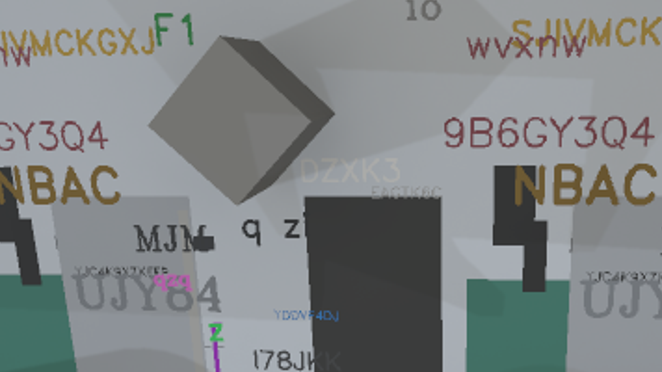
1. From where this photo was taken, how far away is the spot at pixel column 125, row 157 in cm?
19.7
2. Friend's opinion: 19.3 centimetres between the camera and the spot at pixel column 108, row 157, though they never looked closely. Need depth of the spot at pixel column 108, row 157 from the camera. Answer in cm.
19.8
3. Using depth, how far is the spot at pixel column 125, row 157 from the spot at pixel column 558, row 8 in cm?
12.8
